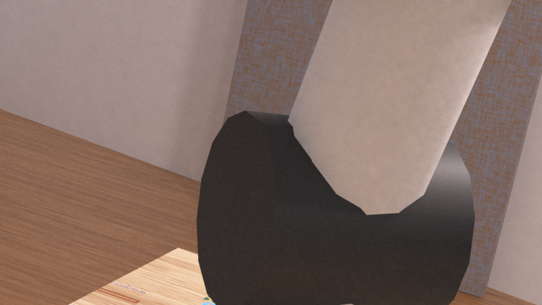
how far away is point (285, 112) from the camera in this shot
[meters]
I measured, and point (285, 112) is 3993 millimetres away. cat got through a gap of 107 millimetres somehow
From what you told me, 3.993 meters.
